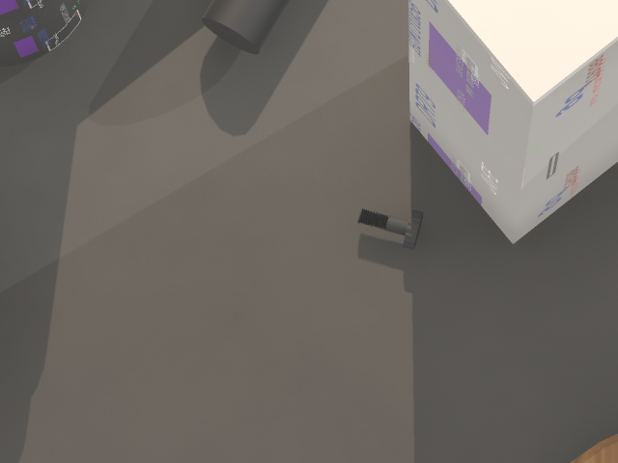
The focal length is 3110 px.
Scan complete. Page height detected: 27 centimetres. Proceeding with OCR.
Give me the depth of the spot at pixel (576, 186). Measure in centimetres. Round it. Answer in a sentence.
I'd estimate 113 centimetres.
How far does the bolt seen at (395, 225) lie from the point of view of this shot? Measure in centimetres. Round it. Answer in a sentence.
The bolt seen at (395, 225) sits about 113 centimetres away.
